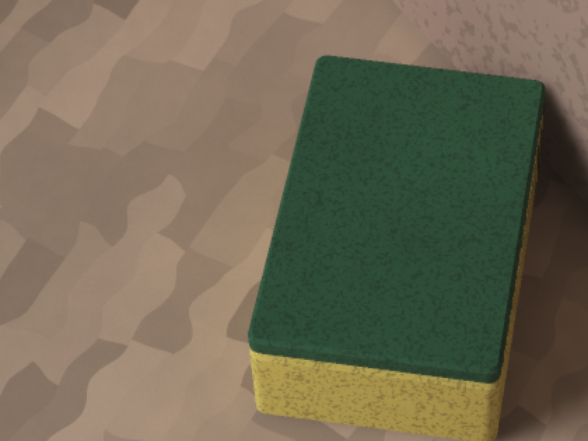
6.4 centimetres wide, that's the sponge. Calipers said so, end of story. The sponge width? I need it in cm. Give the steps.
Actual size = 6.4 cm (given)
So the width is 6.4 cm.
